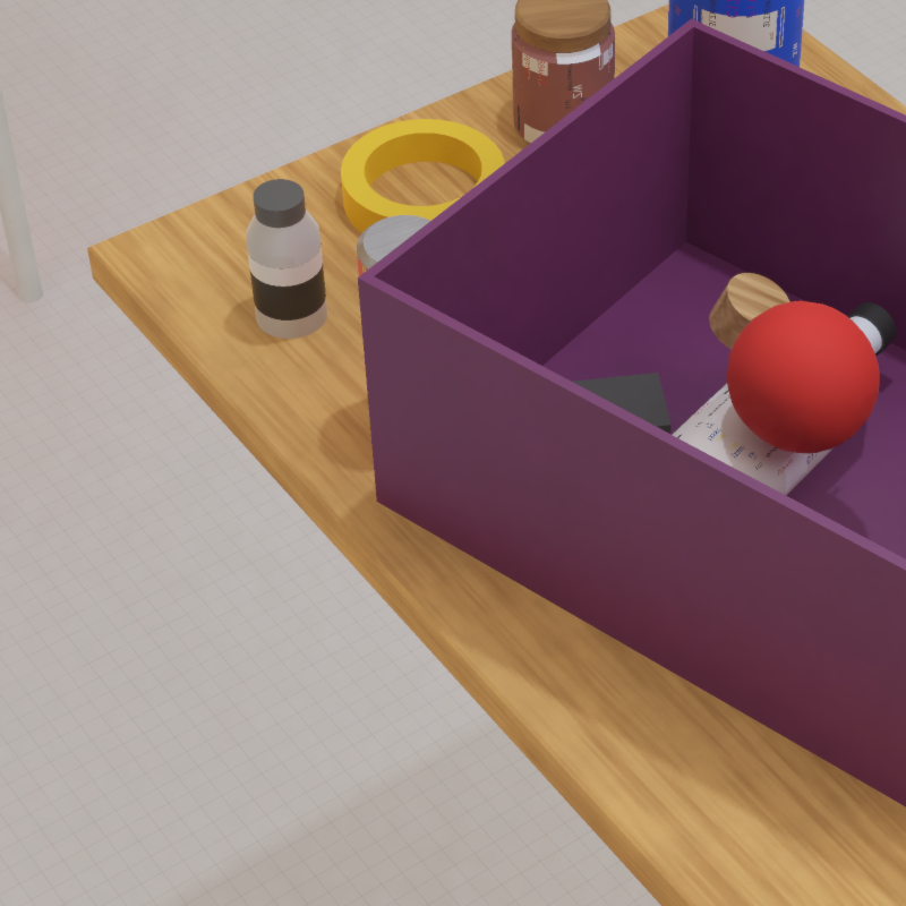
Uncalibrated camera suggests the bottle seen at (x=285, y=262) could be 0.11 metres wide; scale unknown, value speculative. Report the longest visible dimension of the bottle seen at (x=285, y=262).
0.1 metres

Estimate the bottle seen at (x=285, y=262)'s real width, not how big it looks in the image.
0.04 metres

